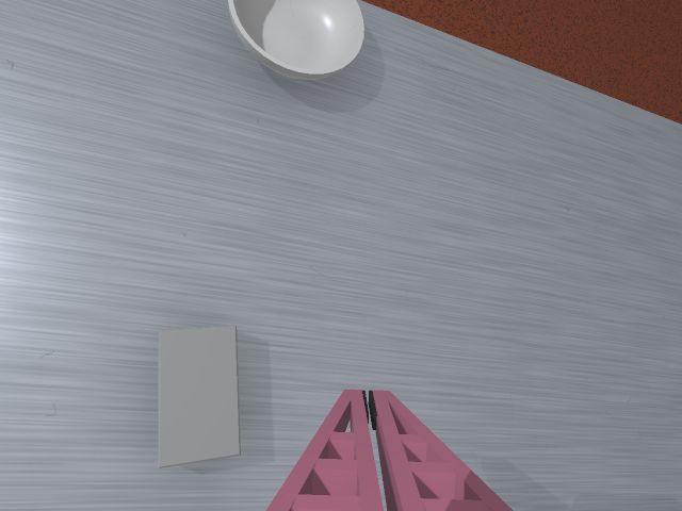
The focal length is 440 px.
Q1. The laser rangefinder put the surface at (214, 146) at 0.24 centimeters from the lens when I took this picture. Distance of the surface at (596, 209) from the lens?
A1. about 36.5 centimeters

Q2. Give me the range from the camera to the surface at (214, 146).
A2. 0.24 centimeters can't be right. It looks like about 25.8 centimeters.

